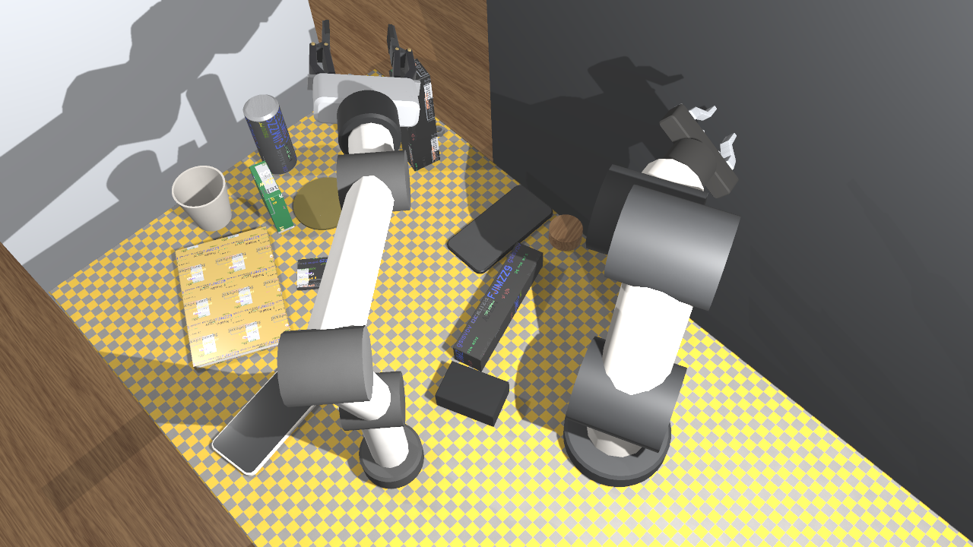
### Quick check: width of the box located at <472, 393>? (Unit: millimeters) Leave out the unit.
62

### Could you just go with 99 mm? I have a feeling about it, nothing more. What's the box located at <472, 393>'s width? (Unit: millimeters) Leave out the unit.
62

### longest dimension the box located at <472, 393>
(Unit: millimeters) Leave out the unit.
87

